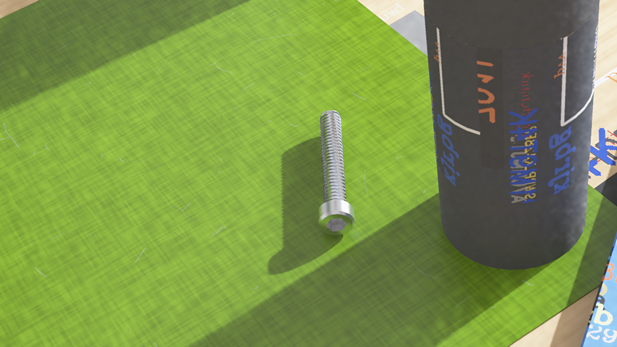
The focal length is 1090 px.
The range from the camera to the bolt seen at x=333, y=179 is 472 millimetres.
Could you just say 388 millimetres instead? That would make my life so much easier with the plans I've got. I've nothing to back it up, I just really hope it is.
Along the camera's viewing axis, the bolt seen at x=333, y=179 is 472 millimetres out.
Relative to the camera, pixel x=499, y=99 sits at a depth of 374 millimetres.
